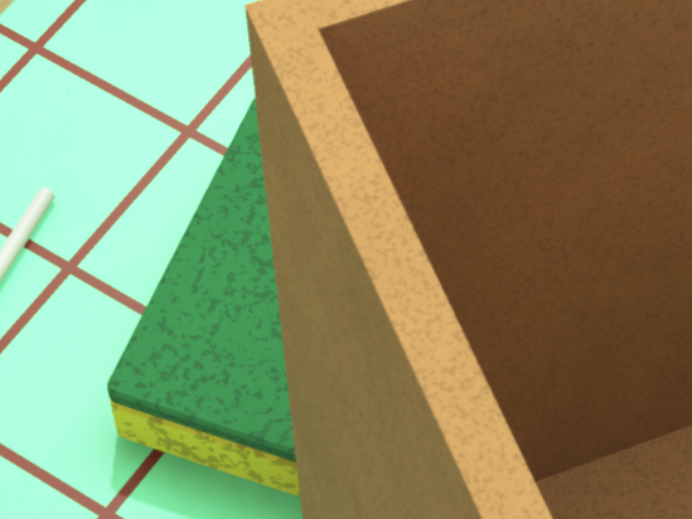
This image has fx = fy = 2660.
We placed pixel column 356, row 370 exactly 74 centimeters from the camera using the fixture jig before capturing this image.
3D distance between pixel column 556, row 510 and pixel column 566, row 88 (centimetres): 23.8
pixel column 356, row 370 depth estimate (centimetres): 74
